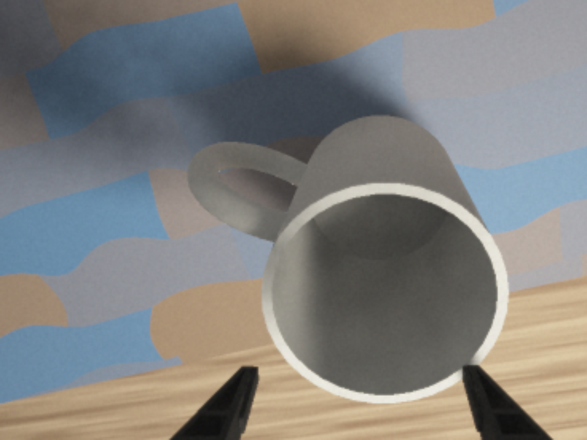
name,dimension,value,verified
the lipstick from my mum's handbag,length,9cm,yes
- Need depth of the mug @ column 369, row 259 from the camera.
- Approximately 26cm.
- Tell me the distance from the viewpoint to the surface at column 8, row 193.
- Approximately 28cm.
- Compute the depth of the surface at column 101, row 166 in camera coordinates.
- The surface at column 101, row 166 sits about 27cm away.
